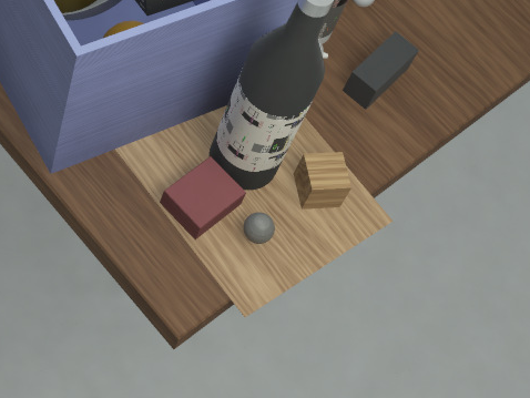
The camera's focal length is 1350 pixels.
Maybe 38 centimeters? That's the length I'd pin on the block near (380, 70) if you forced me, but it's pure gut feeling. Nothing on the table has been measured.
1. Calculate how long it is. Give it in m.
Estimated 0.09 metres.
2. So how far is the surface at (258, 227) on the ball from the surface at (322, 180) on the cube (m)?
Looks like 0.09 metres.
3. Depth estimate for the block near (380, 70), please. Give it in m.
Its depth is about 1.51 metres.
